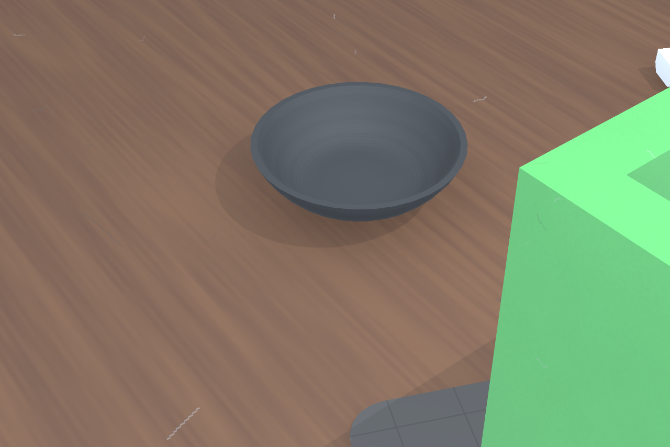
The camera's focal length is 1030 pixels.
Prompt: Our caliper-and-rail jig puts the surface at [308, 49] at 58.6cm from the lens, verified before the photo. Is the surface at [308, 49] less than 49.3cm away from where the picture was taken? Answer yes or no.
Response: No

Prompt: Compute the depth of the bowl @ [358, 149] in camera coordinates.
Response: About 50.5cm

